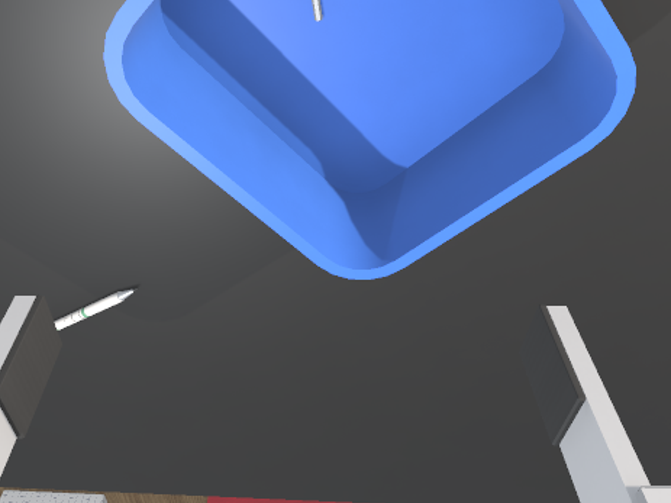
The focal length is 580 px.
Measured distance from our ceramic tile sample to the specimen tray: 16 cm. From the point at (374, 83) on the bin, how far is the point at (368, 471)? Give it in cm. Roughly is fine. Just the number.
46
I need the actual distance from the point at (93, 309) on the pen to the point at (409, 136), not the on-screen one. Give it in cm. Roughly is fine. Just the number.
29
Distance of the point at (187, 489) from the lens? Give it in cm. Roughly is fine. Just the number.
69
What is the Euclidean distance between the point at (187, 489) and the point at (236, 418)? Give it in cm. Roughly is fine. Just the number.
17
